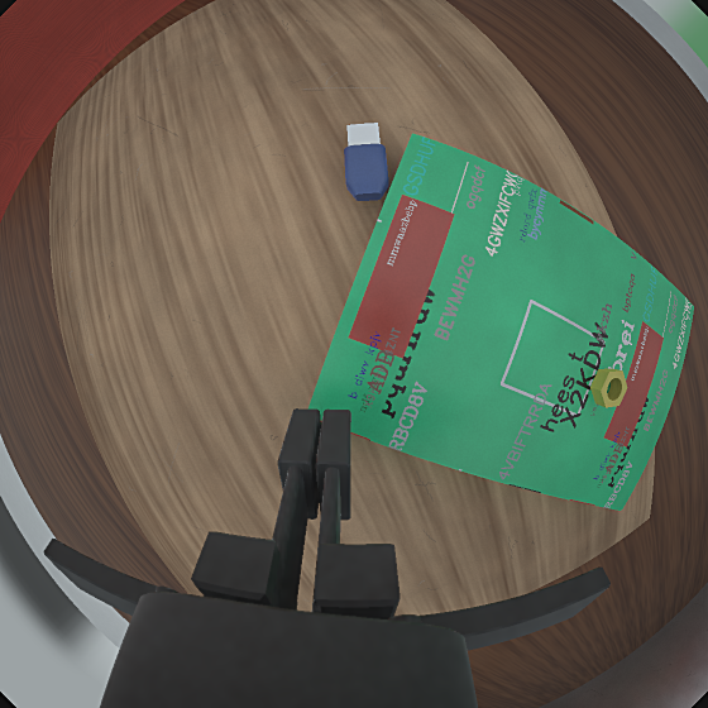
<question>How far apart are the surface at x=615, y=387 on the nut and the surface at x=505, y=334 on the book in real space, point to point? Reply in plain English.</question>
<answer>Straight-line distance, the surface at x=615, y=387 on the nut to the surface at x=505, y=334 on the book: 6.5 cm.</answer>
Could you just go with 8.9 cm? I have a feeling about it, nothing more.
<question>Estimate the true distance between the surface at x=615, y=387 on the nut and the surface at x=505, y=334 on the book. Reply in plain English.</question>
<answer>The straight-line distance between the surface at x=615, y=387 on the nut and the surface at x=505, y=334 on the book is 6.5 cm.</answer>
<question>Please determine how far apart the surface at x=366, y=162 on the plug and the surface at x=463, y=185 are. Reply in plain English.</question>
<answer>As the crow flies, the surface at x=366, y=162 on the plug to the surface at x=463, y=185 is 4.1 cm.</answer>
